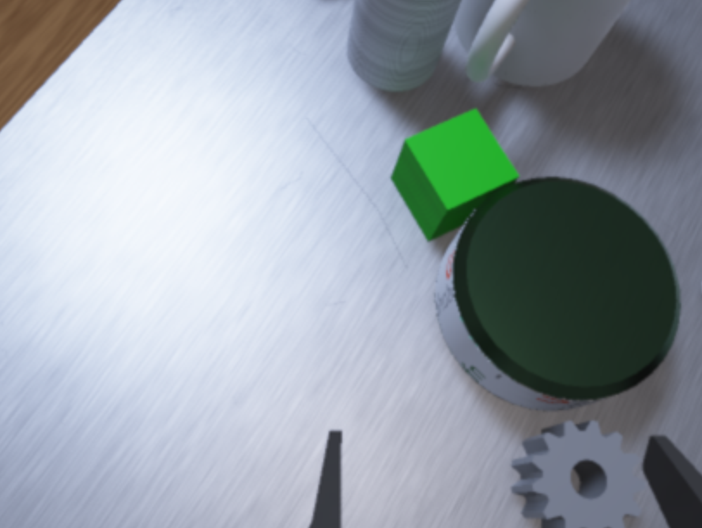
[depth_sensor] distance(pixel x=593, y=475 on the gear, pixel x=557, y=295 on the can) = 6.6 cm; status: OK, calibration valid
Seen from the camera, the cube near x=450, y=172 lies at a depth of 26 cm.
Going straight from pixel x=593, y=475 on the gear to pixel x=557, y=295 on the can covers 6.6 cm.
